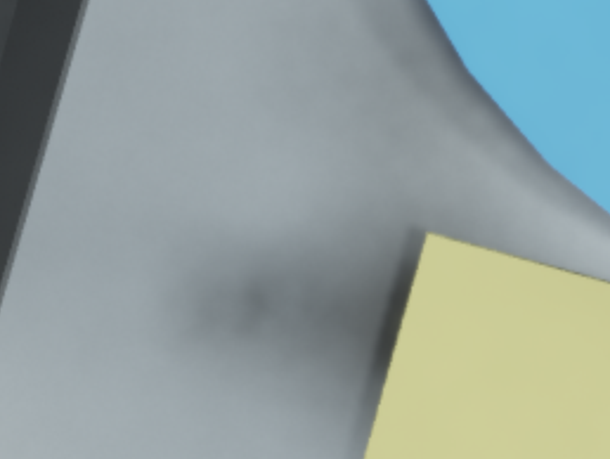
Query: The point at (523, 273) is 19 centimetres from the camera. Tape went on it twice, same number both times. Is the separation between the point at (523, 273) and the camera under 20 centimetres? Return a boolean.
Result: True
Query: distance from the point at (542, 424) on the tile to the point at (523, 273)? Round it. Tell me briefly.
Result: 3 centimetres
